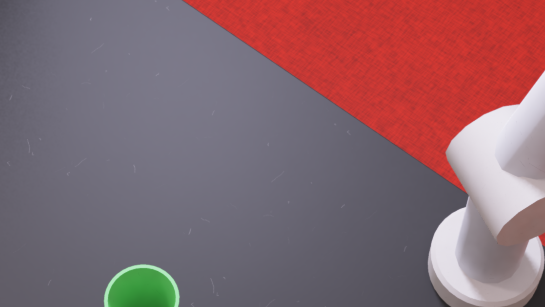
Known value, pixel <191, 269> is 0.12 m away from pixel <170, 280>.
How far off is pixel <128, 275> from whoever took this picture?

Roughly 1.37 m.

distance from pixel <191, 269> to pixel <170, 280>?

0.12 m.

